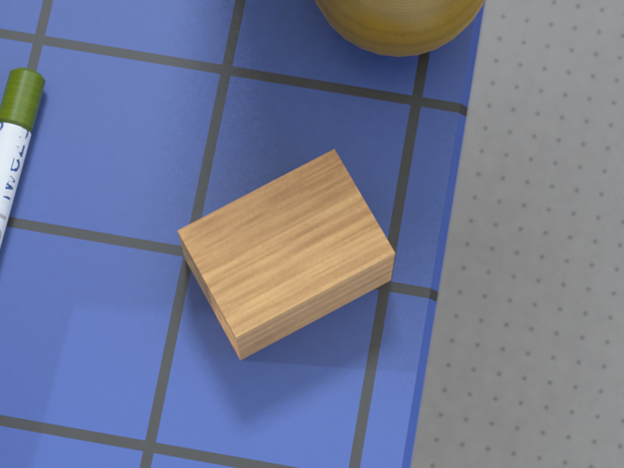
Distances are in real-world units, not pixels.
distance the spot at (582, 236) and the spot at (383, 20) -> 38.7 inches
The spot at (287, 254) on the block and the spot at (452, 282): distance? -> 38 inches
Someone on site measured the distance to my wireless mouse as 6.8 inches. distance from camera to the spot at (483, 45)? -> 54.8 inches
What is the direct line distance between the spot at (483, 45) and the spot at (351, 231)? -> 40.7 inches
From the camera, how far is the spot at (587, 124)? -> 54 inches
